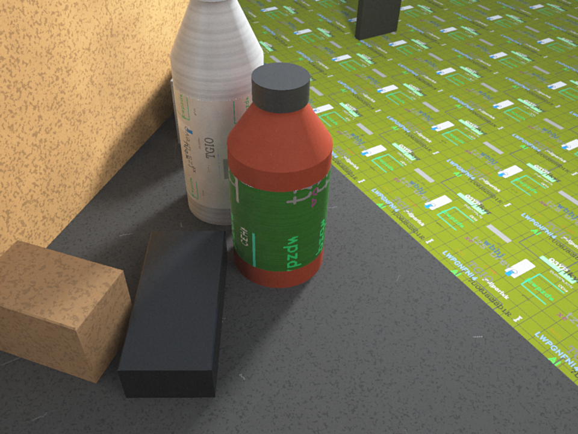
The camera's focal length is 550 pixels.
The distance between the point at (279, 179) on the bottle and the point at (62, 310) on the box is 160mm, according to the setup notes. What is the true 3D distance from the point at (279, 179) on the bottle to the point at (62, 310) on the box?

160mm

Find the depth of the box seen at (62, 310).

about 343mm

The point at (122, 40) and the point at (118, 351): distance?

about 285mm

